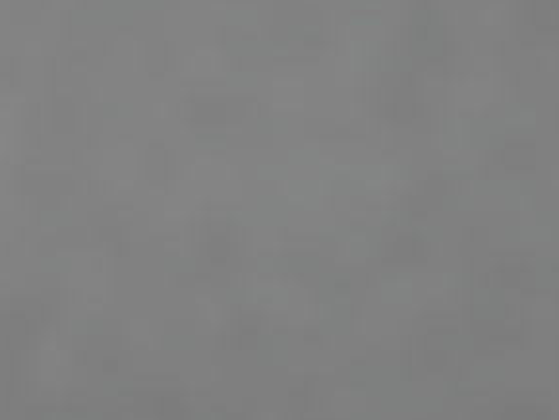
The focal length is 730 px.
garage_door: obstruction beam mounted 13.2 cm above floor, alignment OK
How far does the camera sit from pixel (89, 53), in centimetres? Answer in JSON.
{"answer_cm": 0.7}
